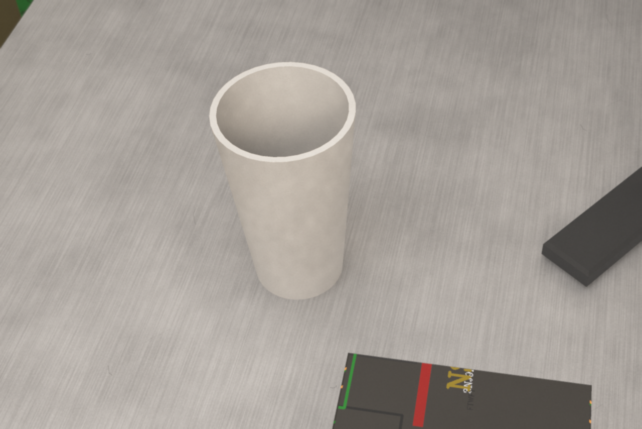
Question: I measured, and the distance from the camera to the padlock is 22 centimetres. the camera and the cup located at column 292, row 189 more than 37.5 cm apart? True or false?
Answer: true

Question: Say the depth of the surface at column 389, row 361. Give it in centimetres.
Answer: 41.8

